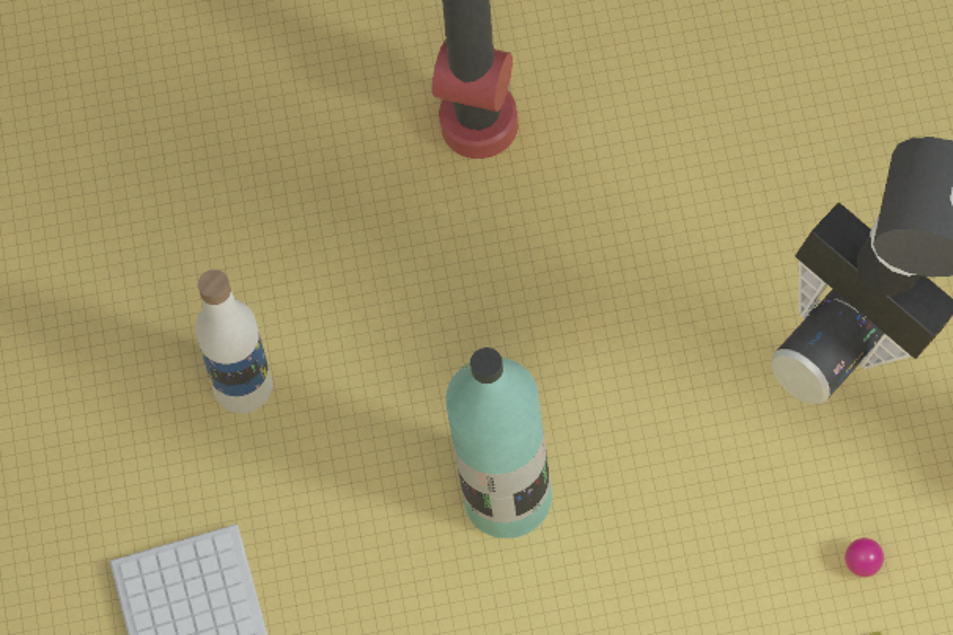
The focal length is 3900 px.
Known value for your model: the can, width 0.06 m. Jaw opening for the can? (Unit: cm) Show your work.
Actual span ≈ 6.0 cm (from the question)
No estimate is needed, so the answer is 6.0 cm.
